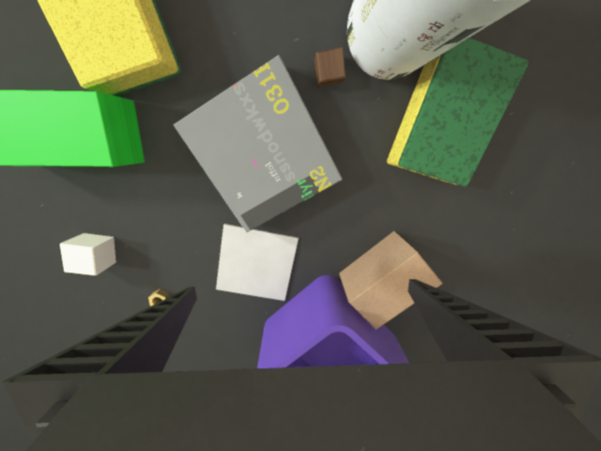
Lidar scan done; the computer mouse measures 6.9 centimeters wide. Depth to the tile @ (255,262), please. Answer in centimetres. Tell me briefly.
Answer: 24 centimeters from the camera.
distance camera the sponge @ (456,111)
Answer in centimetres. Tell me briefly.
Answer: 17.6 centimeters.
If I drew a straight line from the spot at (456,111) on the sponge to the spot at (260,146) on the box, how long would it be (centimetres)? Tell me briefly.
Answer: Roughly 14.1 centimeters in a straight line.
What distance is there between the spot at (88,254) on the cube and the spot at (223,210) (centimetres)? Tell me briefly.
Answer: Around 11.5 centimeters.
